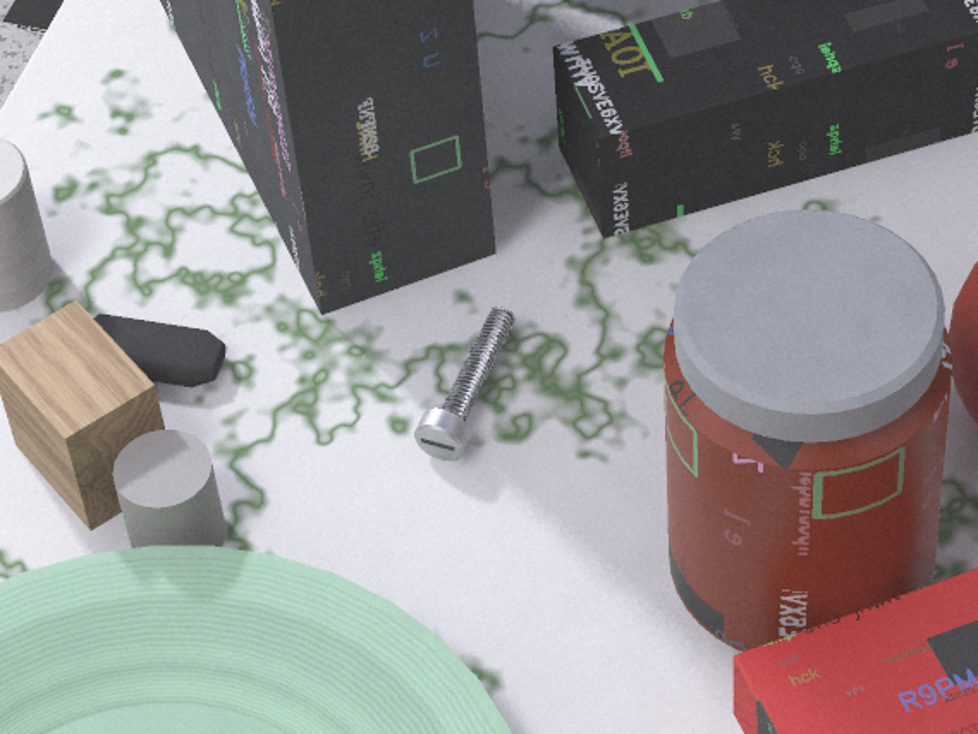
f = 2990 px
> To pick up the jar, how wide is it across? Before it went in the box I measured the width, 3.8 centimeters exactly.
3.8 centimeters
